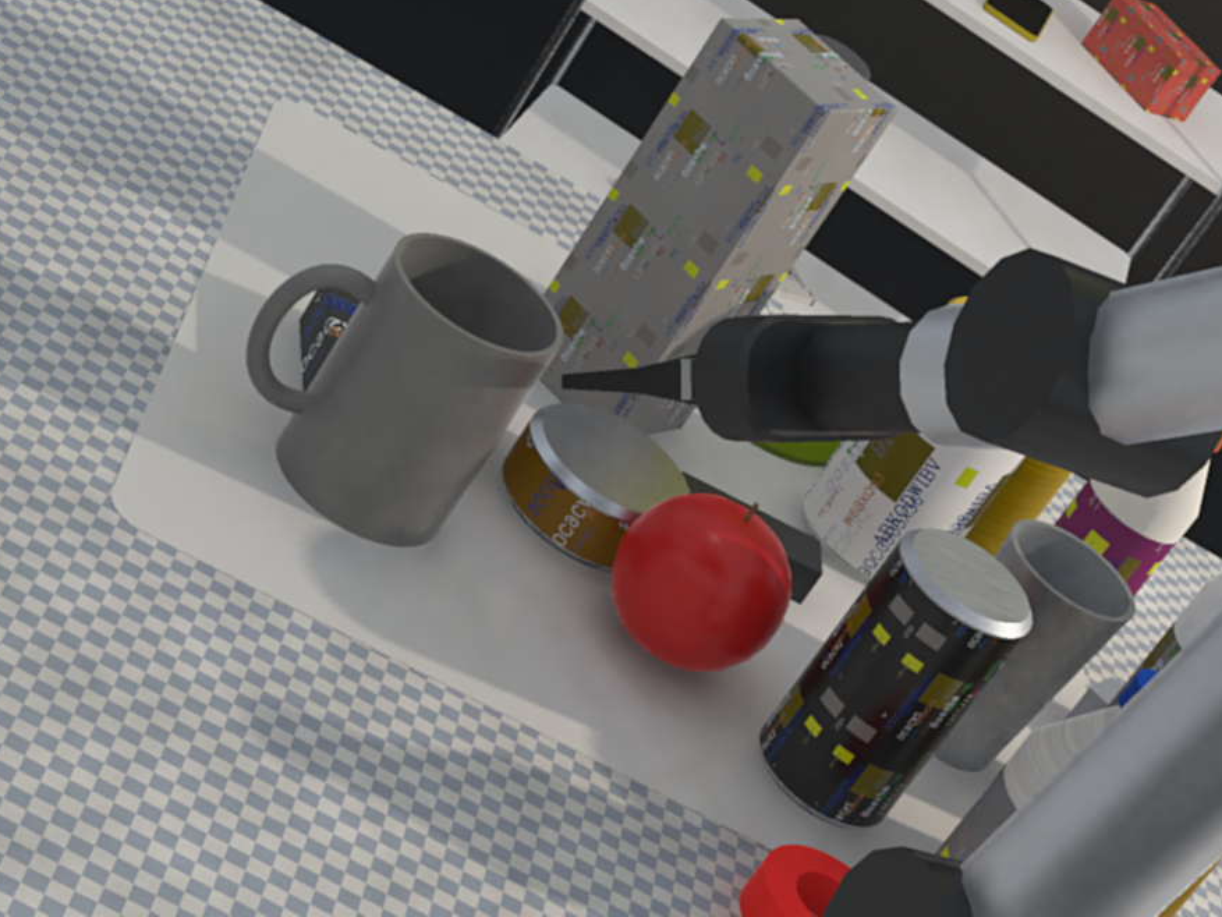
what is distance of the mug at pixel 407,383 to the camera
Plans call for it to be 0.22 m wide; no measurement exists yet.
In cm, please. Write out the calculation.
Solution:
Physical size ≈ 11.2 cm
Endpoints: (270, 296), (496, 443)
Size in the image = √((496 − 270)² + (443 − 296)²) = 270 px
Focal length ≈ 2980 px
Distance from the camera = focal length × physical size ÷ size in the image = 2980 × 11.2 ÷ 270 = 123.6 cm
